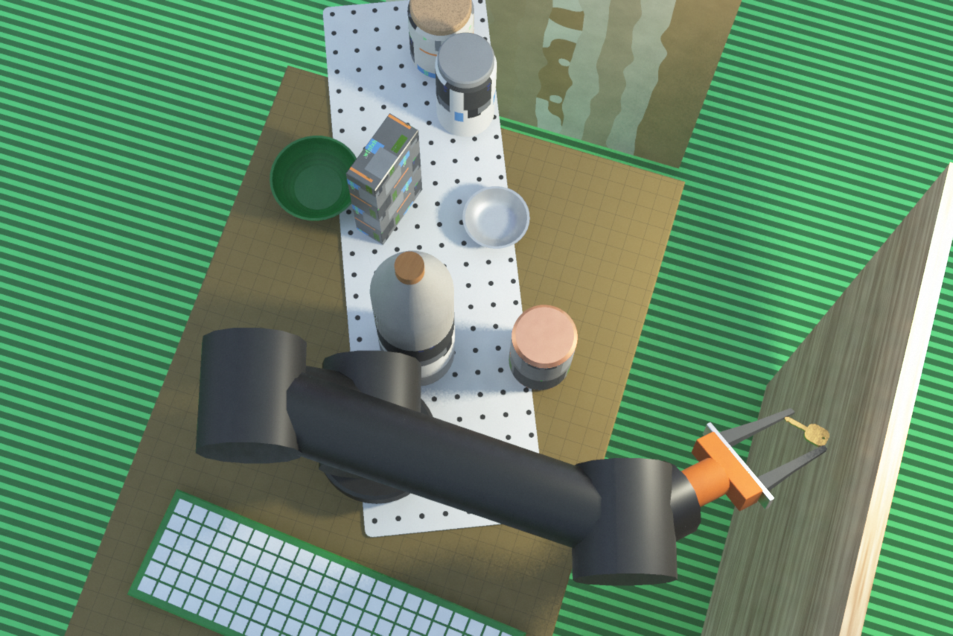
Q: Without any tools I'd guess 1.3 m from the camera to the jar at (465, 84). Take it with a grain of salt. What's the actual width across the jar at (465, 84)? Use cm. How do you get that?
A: Distance: about 168.3 cm
Endpoints: (435, 84), (495, 84)
Apparent size = 495 - 435 = 60 px
Focal length: about 1430 px
Actual size = distance * apparent size / focal length = 168.3 * 60 / 1430 = 7.1 cm
